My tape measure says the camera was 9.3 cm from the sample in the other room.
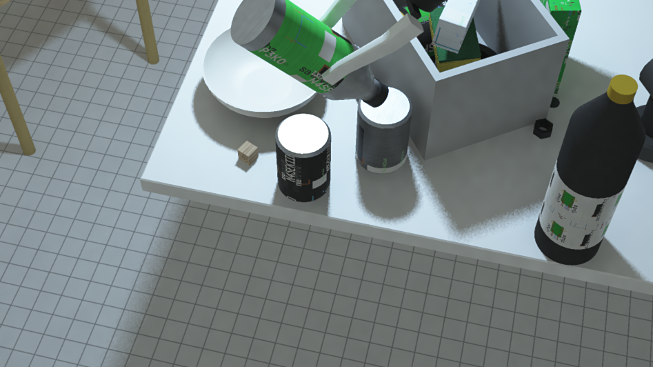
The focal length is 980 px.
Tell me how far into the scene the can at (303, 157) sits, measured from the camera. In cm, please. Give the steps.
Real size ≈ 12.4 cm
Edges: (303, 114), (303, 201)
Size in pixels = 201 - 114 = 87 px
Depth = focal length · real size / size in pixels = 980 · 12.4 / 87 = 139.7 cm
